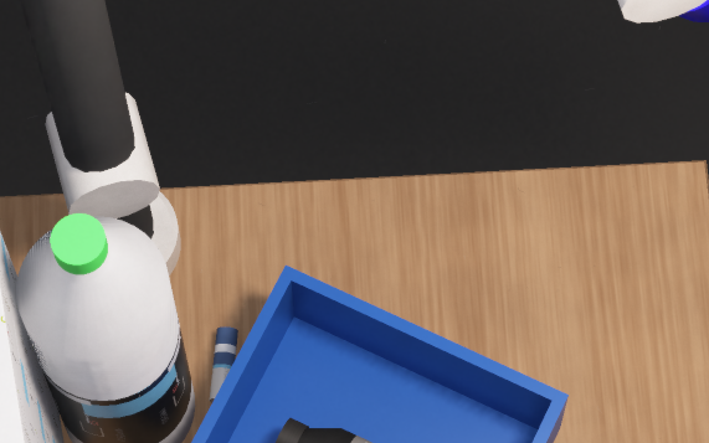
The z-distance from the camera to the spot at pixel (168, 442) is 5 feet.
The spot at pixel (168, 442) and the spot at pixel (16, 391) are 1 foot apart.
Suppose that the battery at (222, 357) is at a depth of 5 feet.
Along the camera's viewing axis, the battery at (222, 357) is 5 feet out.
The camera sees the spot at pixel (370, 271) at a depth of 5 feet.
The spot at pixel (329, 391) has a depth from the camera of 5 feet.
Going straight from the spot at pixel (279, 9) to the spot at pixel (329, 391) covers 3 feet.
